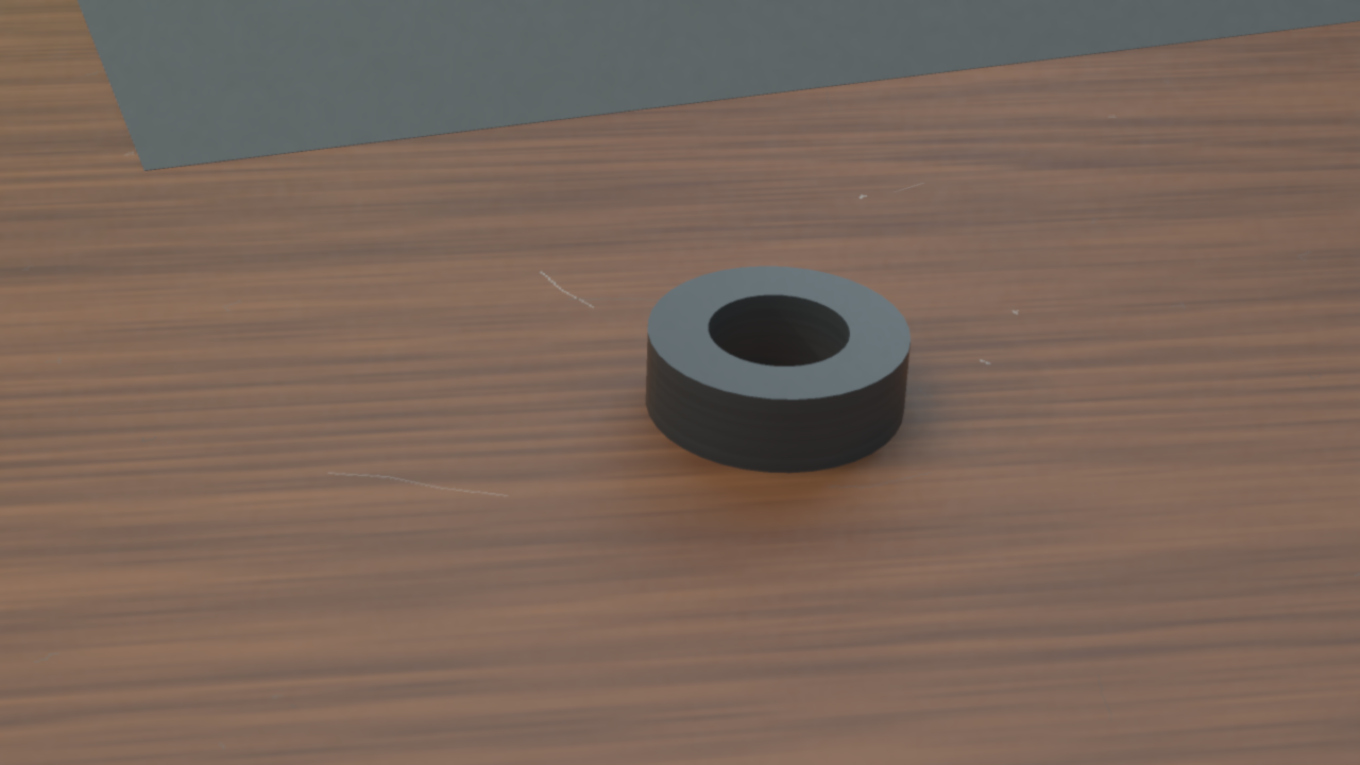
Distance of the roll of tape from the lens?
~568 mm
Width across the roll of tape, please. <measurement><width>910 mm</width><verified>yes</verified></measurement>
910 mm can't be right. It looks like about 58 mm.
